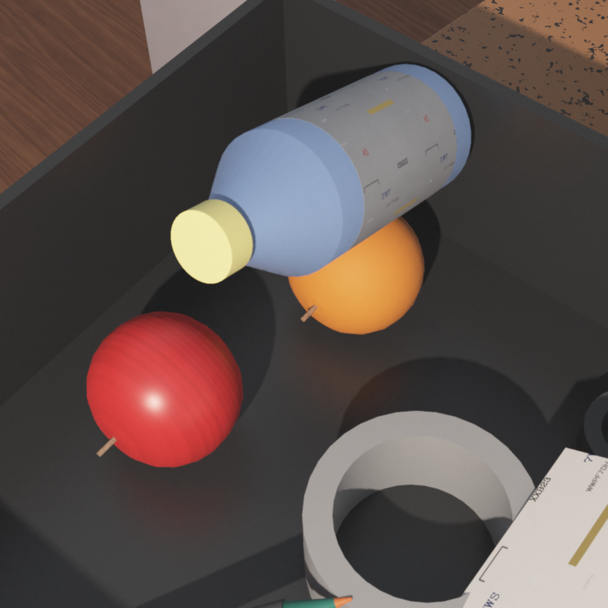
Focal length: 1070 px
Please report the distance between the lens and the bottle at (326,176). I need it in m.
0.426
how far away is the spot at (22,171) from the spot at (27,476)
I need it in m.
1.439
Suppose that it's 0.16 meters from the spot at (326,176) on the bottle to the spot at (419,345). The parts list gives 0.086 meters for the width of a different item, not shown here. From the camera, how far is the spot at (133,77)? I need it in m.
1.996
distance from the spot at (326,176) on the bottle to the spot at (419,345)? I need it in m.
0.16
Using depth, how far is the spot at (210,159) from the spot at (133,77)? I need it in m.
1.483
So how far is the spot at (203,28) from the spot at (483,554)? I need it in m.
1.265
